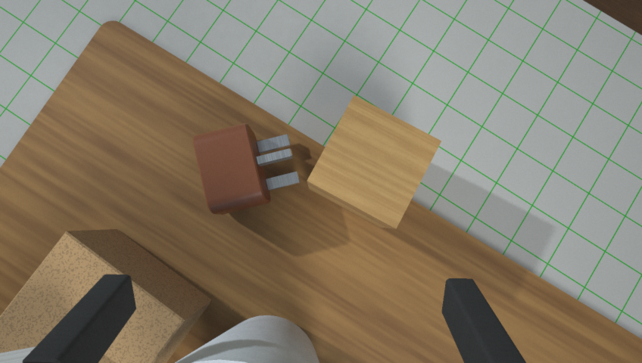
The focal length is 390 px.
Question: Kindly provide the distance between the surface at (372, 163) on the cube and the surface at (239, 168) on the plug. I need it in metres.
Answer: 0.066

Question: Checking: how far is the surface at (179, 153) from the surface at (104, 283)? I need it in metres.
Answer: 0.122

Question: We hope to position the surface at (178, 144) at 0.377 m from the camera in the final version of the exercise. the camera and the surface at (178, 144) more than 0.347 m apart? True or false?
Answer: false

